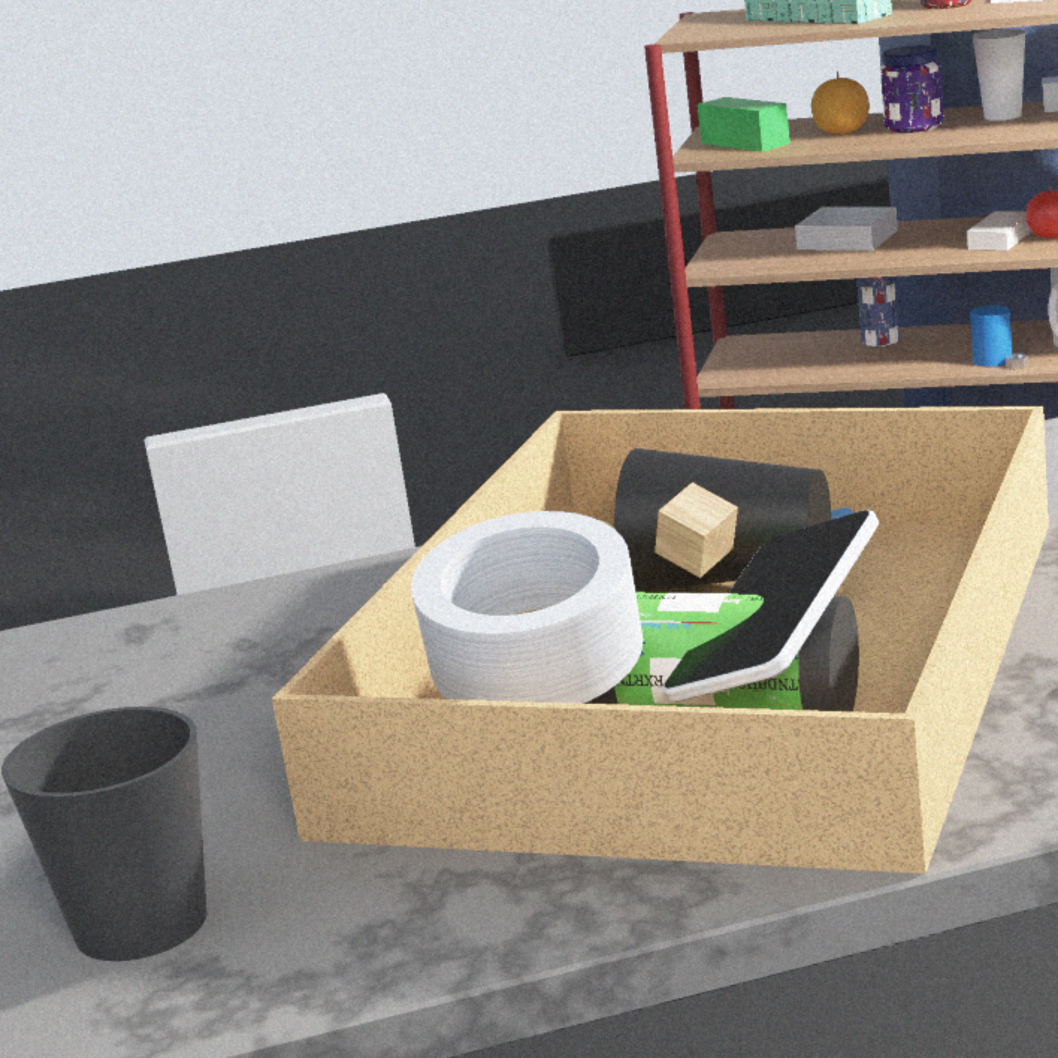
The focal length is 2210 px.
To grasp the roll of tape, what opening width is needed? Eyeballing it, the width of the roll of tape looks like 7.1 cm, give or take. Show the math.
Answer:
Distance from the camera ≈ 102.7 cm
Endpoints: (420, 630), (634, 594)
Span in pixels = sqrt((634 - 420)^2 + (630 - 594)^2) = 217 px
Real span = distance from the camera * span in pixels / focal length = 102.7 * 217 / 2210 = 10.1 cm
